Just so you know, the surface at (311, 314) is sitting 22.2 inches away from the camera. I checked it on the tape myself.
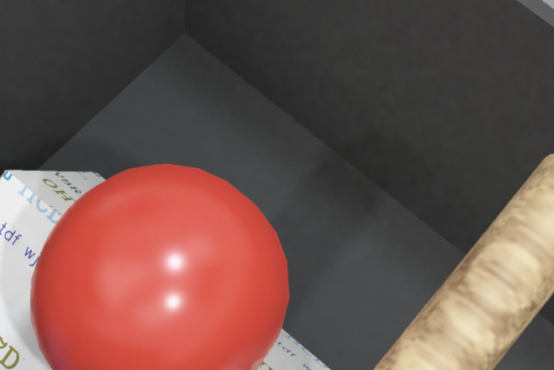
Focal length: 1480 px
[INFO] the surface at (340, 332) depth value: 22.1 inches.
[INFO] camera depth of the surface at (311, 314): 22.2 inches.
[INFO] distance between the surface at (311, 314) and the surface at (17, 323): 5.2 inches.
